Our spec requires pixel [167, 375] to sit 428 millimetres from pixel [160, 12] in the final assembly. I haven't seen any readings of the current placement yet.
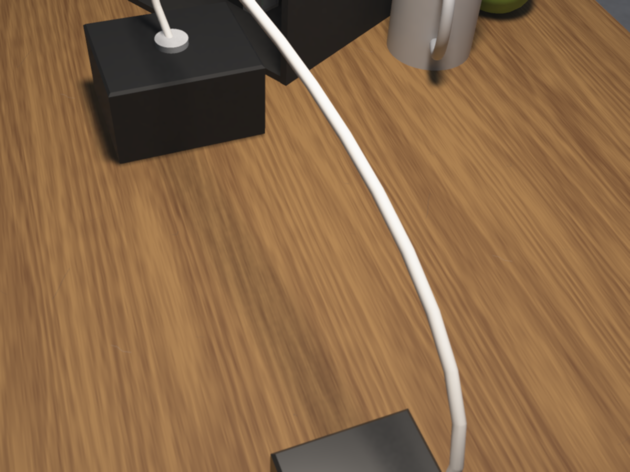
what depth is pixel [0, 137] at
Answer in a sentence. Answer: The camera sees pixel [0, 137] at a depth of 612 millimetres.
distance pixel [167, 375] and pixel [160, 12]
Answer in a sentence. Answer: Pixel [167, 375] and pixel [160, 12] are 274 millimetres apart.
